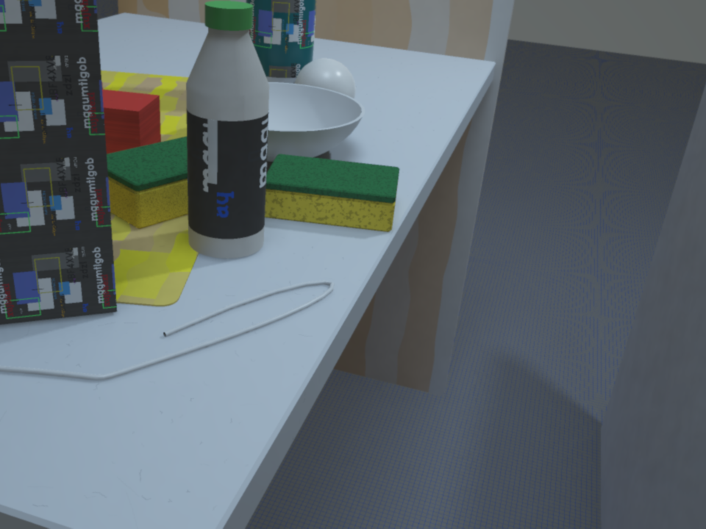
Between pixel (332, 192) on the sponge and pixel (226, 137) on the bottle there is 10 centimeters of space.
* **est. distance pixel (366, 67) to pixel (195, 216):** 54 centimeters
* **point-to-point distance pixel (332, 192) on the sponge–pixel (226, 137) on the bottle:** 10 centimeters
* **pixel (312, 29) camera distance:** 71 centimeters
